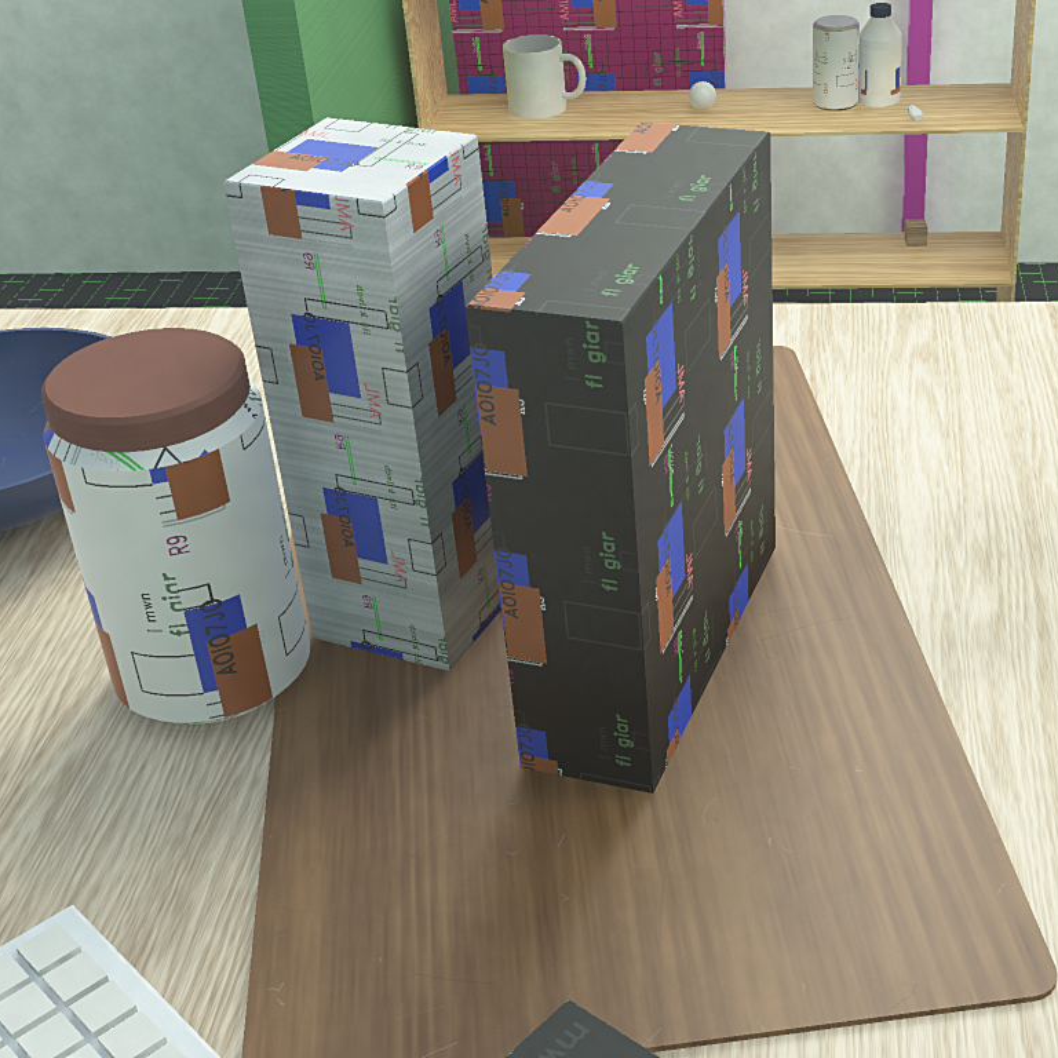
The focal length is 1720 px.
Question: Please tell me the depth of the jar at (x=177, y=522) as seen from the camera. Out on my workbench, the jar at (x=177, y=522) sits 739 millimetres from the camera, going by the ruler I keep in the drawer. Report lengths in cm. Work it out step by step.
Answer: Depth = 73.9 cm (your figure)
Answer: 73.9 cm
